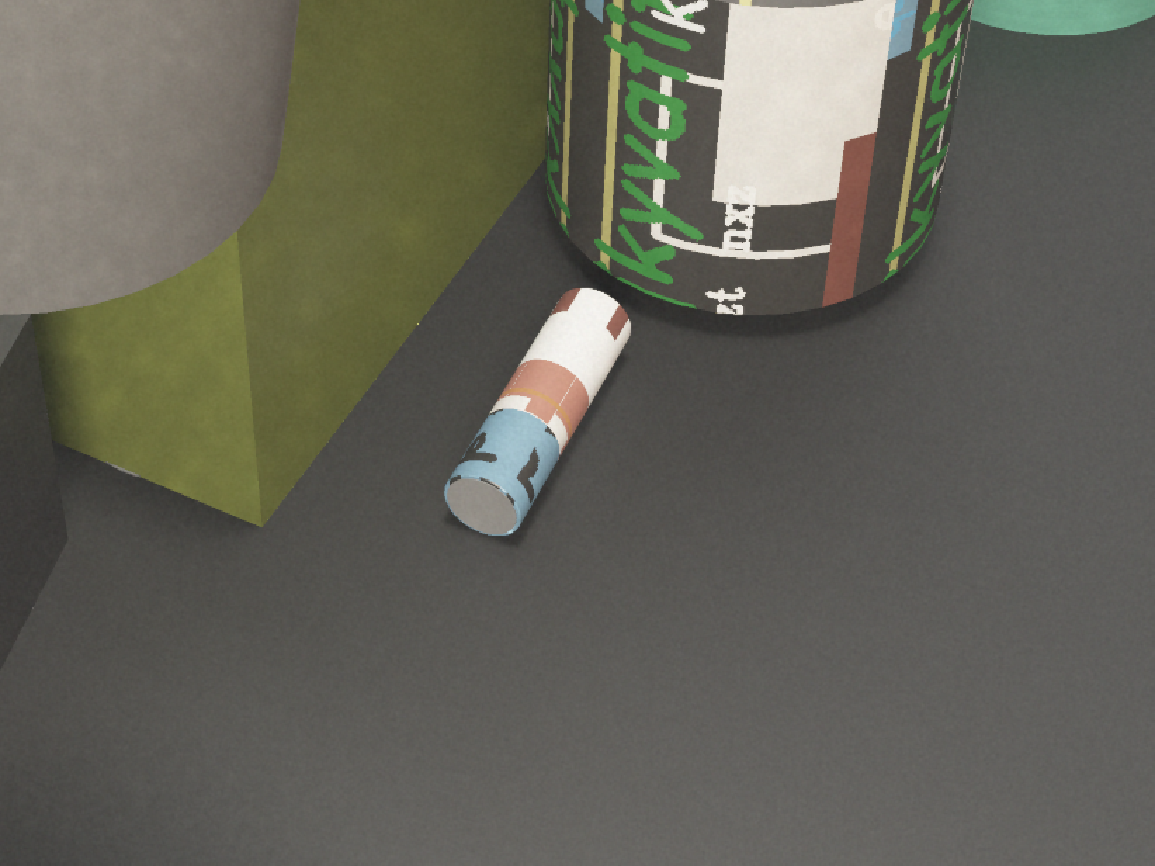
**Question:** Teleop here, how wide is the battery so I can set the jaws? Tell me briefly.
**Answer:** Around 14 millimeters across.

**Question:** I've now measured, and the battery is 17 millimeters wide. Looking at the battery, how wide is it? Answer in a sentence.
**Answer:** You said it's 17 millimeters.

